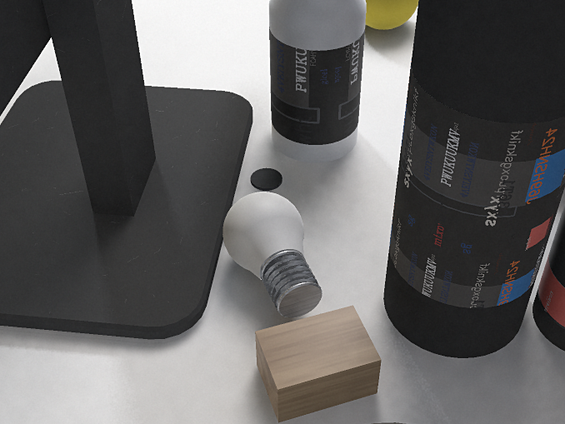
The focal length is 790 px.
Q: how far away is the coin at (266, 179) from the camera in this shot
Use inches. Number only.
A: 19.9
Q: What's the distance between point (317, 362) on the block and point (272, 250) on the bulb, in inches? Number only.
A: 2.8
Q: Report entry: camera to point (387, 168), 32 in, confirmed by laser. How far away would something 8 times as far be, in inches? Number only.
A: 256
